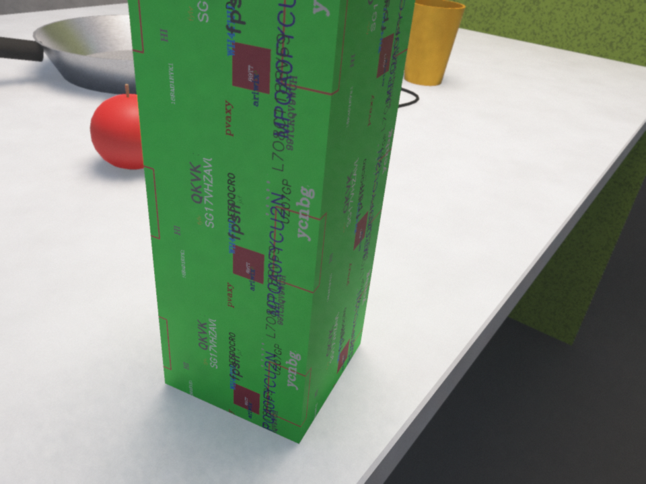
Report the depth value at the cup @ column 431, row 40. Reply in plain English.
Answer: The camera is separated from the cup @ column 431, row 40 by 71.5 cm.
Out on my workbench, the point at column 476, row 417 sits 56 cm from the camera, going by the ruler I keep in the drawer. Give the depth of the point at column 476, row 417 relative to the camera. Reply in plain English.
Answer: The distance between the lens and the point at column 476, row 417 is 56 cm.
